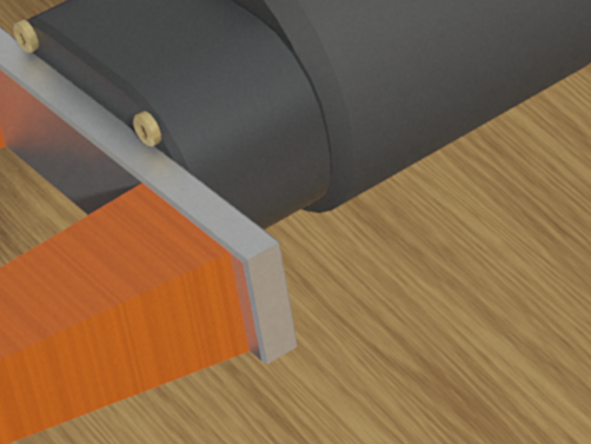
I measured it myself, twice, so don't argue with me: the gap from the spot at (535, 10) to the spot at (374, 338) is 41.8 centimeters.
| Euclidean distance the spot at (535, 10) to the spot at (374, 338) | 41.8 centimeters |
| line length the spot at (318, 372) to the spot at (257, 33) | 42.8 centimeters |
